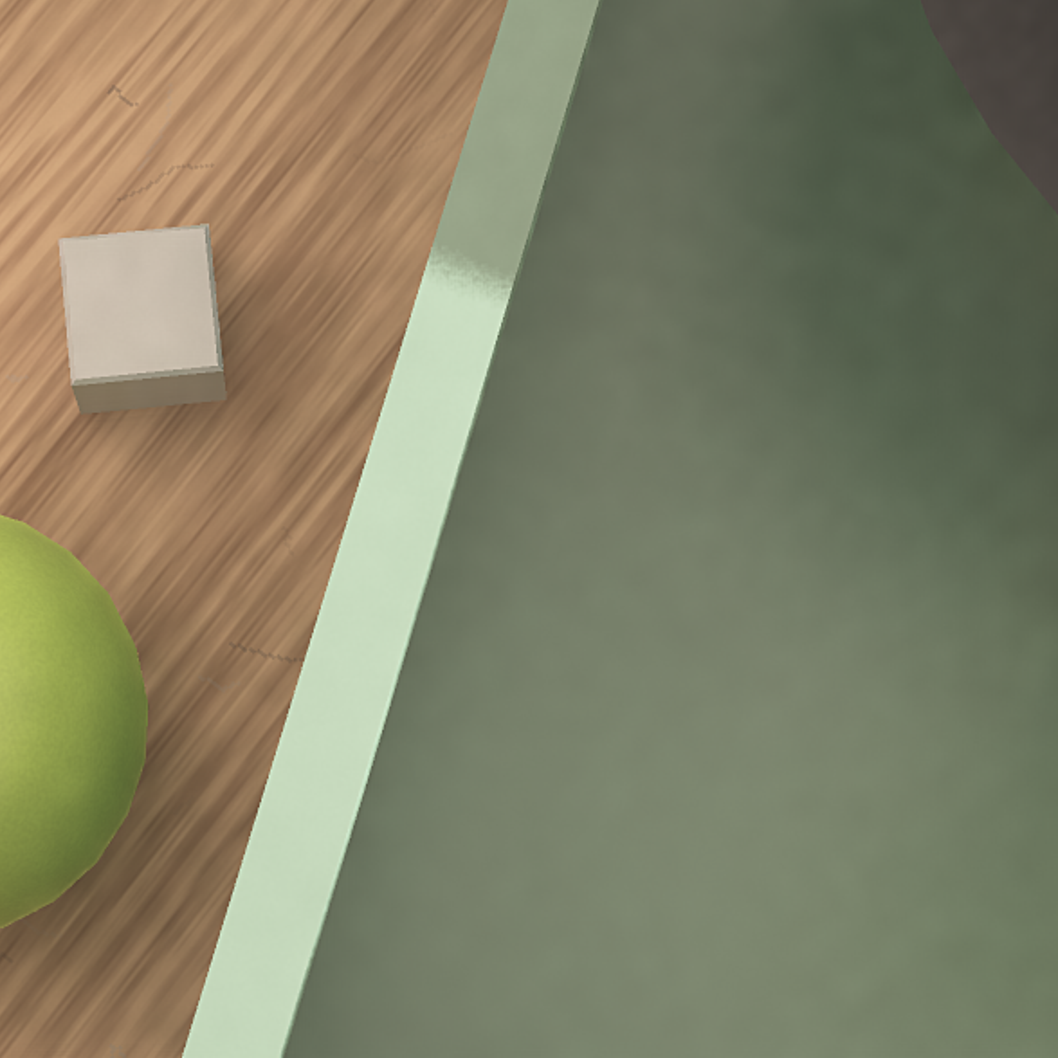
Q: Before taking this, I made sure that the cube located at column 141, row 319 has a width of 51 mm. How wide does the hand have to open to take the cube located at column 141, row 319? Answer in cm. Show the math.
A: True size = 5.1 cm (from the question)
So the width is 5.1 cm.
